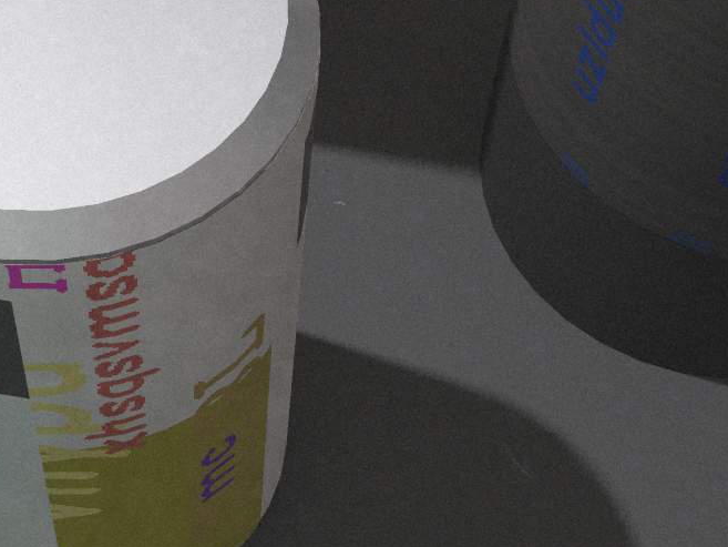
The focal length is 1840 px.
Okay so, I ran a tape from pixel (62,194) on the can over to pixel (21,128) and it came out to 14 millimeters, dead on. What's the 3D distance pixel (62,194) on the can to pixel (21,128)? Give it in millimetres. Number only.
14
